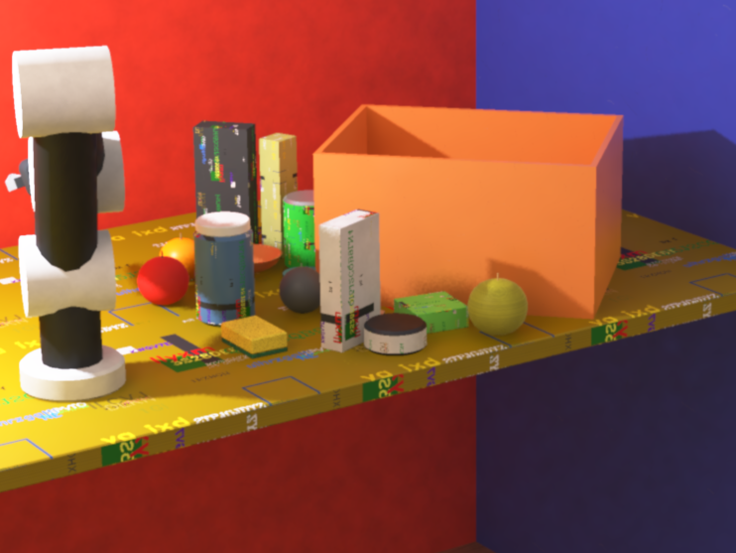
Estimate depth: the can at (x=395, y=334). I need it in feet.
Approximately 10 ft
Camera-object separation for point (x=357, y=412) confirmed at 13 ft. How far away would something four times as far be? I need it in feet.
52 ft
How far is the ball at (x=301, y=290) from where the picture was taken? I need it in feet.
Approximately 10.3 ft
